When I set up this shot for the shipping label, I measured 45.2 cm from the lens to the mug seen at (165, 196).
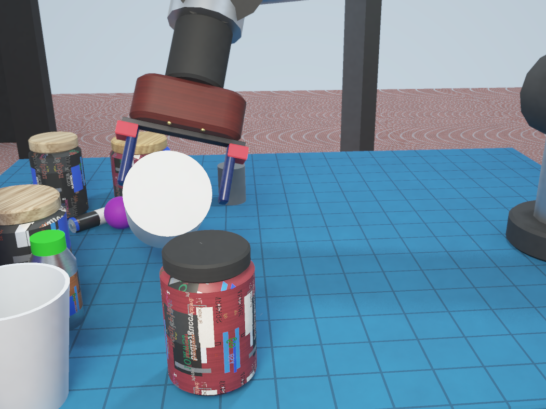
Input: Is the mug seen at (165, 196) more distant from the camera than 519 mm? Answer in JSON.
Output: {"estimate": false}
